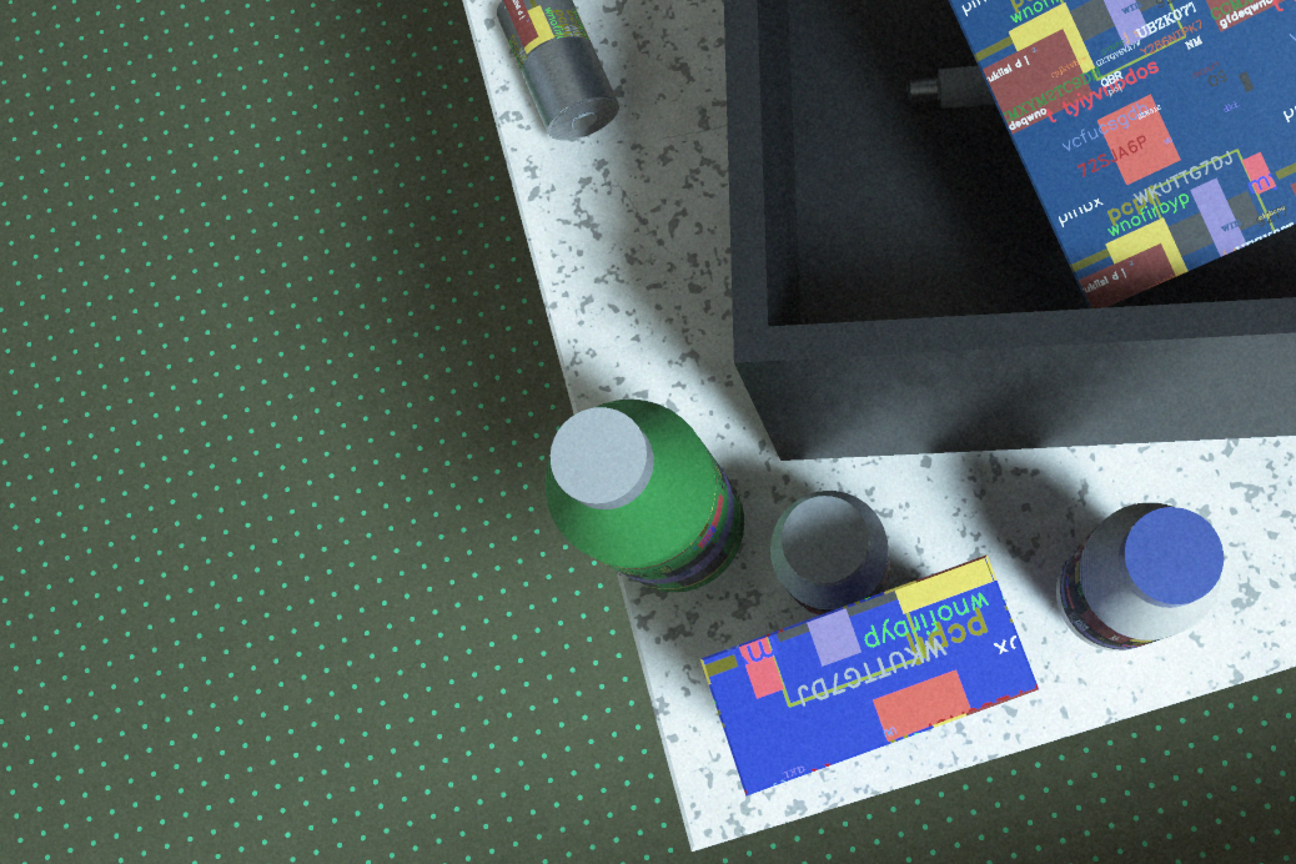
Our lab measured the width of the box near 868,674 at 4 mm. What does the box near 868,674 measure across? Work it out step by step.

4 mm can't be right, so I'll go by the picture.
Distance ≈ 41.8 cm
Opposite edges: (843, 606), (892, 741)
Size in the image = √((892 − 843)² + (741 − 606)²) = 144 px
Focal length ≈ 1480 px
Real size = distance × size in the image / focal length = 41.8 × 144 / 1480 = 4.1 cm
